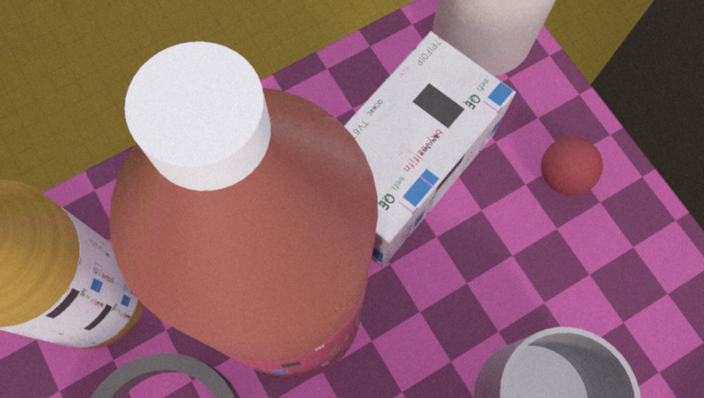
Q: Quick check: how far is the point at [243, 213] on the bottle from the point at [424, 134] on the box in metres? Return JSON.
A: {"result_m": 0.249}
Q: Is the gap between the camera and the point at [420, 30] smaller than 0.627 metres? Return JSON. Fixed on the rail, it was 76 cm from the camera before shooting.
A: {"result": false}
